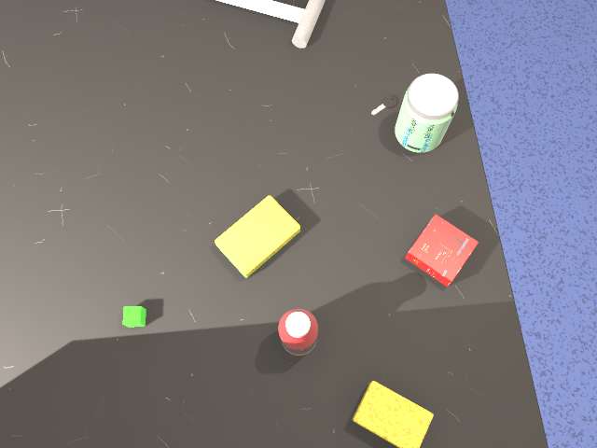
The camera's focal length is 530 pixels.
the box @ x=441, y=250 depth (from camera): 30.1 in.
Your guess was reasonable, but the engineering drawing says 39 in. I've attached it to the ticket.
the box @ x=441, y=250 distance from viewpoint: 39 in.
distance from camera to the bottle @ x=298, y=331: 33 in.
